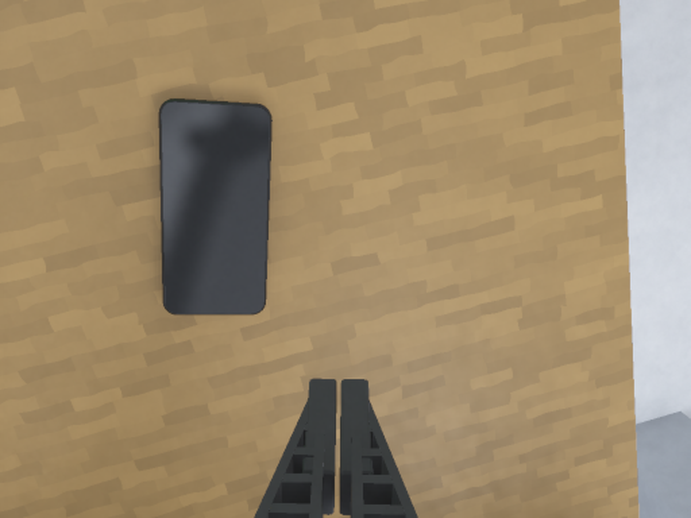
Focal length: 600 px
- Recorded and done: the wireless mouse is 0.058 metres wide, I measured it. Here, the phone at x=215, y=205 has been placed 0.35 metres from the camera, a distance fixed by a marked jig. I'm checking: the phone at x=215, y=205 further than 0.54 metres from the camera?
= No.
